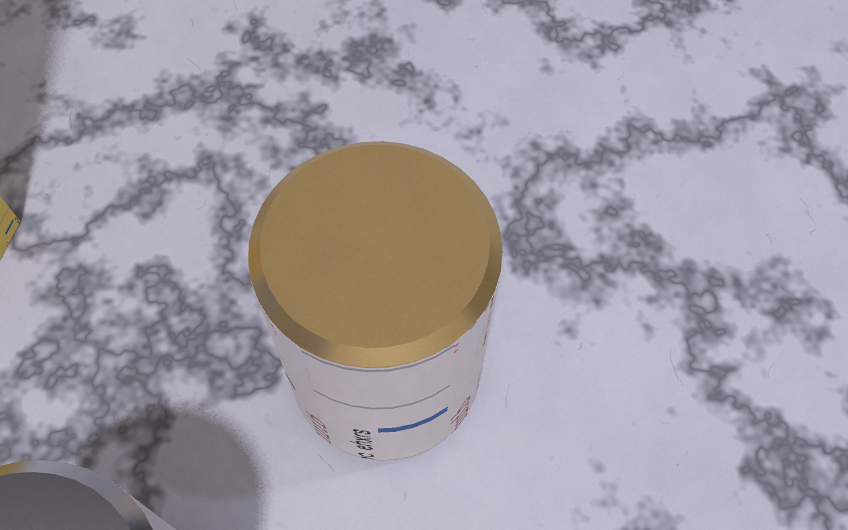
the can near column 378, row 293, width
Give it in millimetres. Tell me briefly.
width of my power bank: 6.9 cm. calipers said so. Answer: Maybe 71mm.
